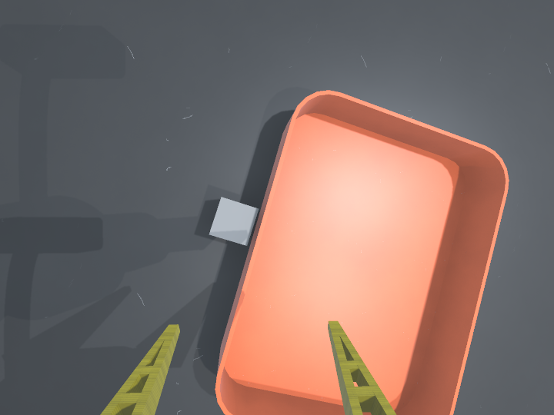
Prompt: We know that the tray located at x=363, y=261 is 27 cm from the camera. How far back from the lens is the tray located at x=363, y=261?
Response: 27 cm.

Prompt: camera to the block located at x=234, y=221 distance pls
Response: It's 22.3 cm away.

